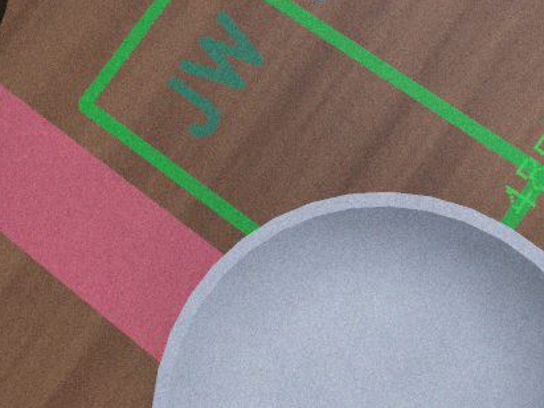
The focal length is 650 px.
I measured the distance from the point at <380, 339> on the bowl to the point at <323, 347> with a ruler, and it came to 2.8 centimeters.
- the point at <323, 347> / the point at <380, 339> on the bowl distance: 2.8 centimeters.
